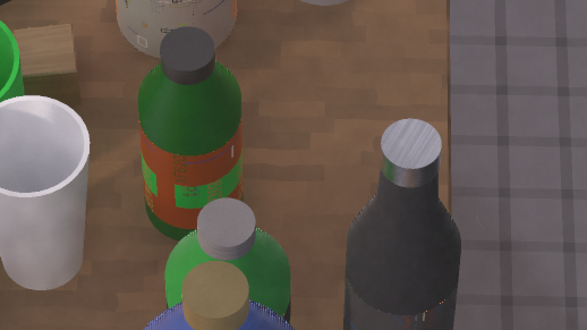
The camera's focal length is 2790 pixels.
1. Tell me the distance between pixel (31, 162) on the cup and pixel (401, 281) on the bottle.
roughly 0.26 m
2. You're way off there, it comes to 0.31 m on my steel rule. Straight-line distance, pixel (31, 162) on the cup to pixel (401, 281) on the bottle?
0.31 m
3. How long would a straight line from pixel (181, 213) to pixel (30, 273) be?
roughly 0.11 m
